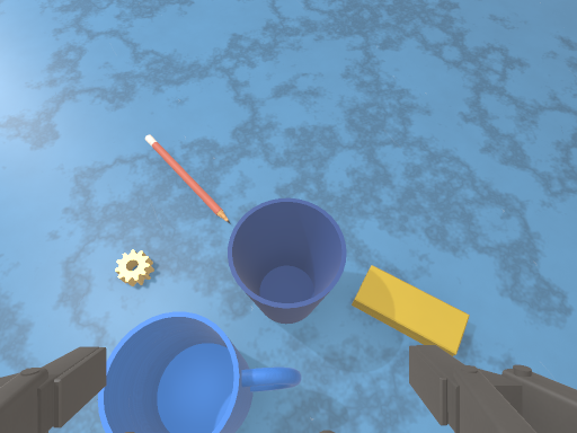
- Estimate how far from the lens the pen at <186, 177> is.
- It's roughly 37.6 cm from the lens.
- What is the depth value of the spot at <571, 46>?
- The camera is 48.8 cm from the spot at <571, 46>.
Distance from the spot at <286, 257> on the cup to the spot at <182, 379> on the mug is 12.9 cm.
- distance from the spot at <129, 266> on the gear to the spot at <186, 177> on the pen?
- It comes to 10.5 cm.
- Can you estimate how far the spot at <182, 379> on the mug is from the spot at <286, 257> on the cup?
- It comes to 12.9 cm.
